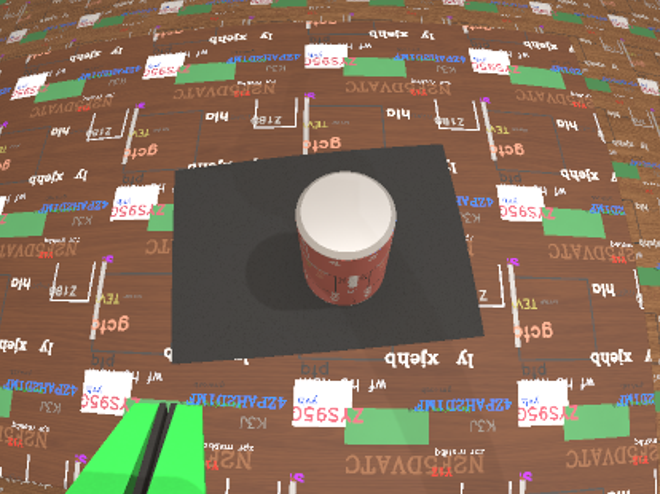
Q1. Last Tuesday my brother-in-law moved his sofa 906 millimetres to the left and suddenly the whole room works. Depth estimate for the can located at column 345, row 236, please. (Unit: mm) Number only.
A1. 370

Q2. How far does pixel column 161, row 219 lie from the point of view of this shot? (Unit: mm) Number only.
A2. 504

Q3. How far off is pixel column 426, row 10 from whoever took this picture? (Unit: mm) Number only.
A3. 1647

